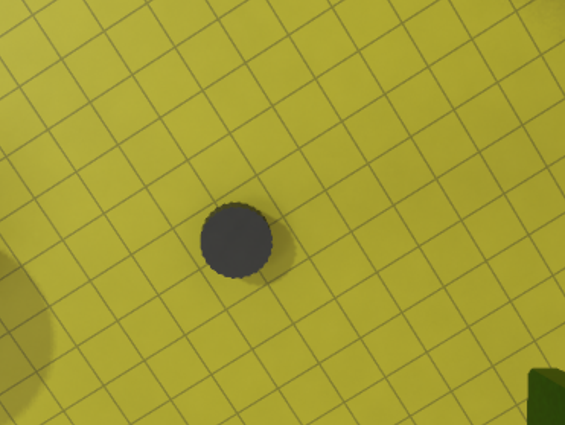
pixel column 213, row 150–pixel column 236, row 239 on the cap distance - 3.4 cm
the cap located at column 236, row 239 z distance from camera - 24.3 cm
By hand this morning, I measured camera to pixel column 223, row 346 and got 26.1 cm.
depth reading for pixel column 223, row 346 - 26.1 cm
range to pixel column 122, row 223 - 25 cm
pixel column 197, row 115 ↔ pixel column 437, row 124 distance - 8.6 cm
